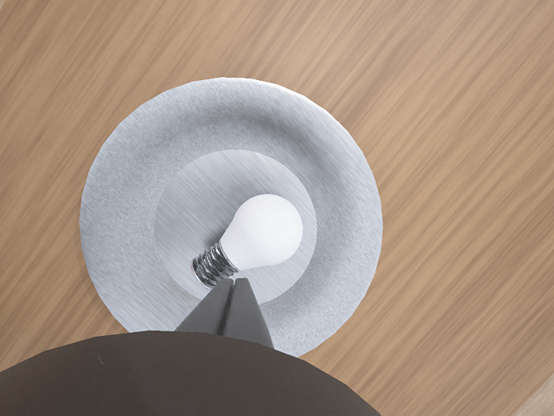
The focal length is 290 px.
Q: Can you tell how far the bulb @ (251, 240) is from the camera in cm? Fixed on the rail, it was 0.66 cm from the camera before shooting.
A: 0.66 cm can't be right. It looks like about 18 cm.
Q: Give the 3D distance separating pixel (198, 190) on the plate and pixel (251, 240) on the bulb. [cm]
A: 6.7 cm.
